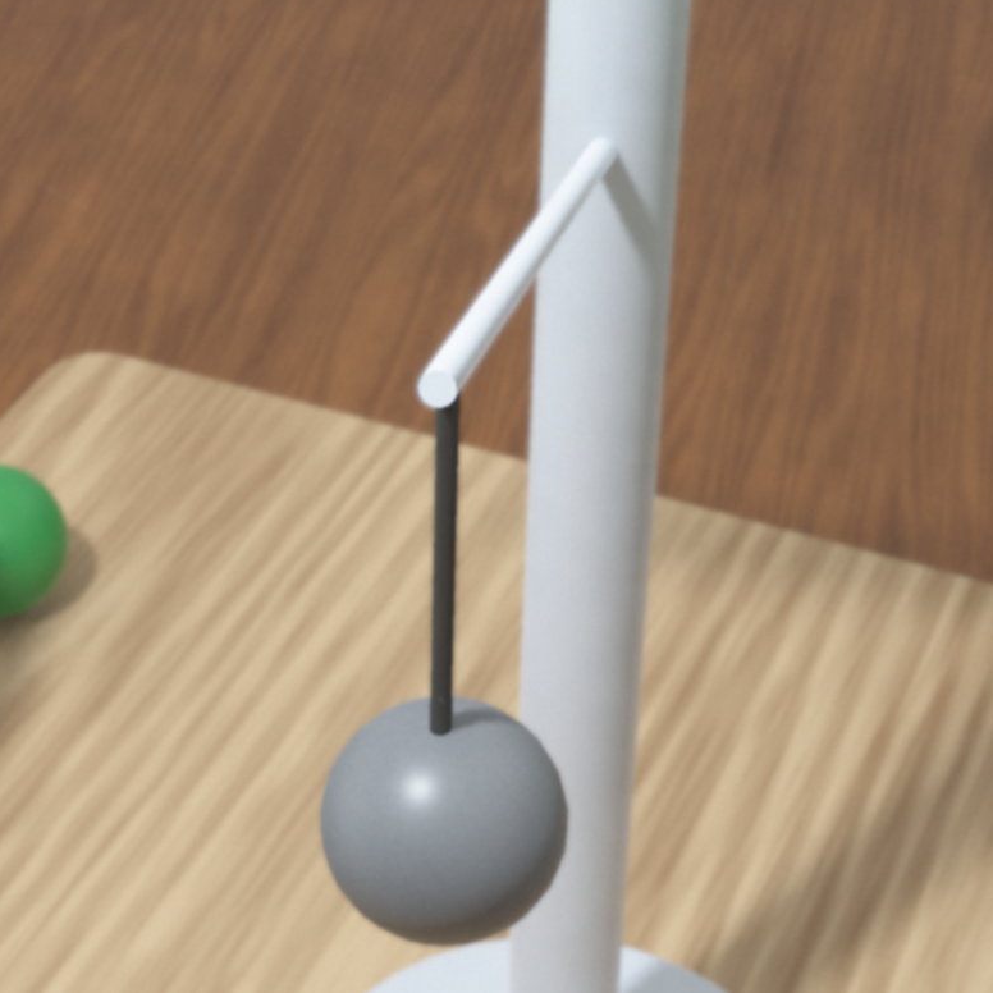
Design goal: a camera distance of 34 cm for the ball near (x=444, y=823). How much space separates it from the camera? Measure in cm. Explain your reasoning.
Real size ~ 3.6 cm
Endpoints: (320, 821), (567, 821)
Size in the image = 567 - 320 = 247 px
Focal length ~ 3070 px
Depth = focal length * real size / size in the image = 3070 * 3.6 / 247 = 44.7 cm
